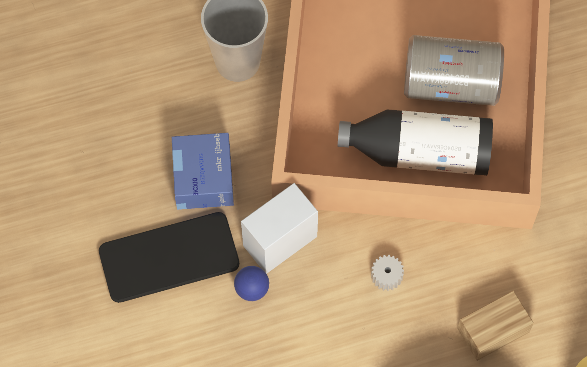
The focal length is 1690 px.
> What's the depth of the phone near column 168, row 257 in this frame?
~192 cm
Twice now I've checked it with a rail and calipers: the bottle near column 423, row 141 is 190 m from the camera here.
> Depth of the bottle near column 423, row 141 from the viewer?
Roughly 191 cm. The 190 m figure must have the wrong number or unit.
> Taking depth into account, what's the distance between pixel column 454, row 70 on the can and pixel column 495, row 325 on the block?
~30 cm
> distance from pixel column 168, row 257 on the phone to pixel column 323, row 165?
~21 cm
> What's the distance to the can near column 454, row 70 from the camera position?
~193 cm
